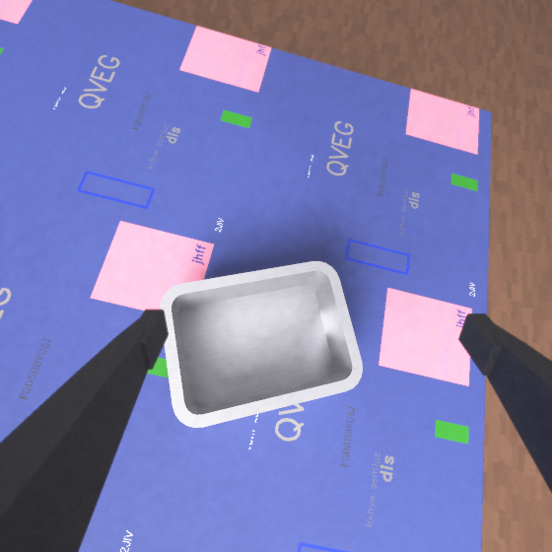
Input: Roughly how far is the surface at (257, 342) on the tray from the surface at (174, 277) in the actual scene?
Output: About 7.9 cm, straight-line.
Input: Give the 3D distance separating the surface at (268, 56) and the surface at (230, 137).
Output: I get 10.2 cm.
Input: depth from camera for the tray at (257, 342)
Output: It's roughly 24.8 cm from the lens.
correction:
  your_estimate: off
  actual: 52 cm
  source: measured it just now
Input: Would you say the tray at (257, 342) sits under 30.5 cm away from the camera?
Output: No.
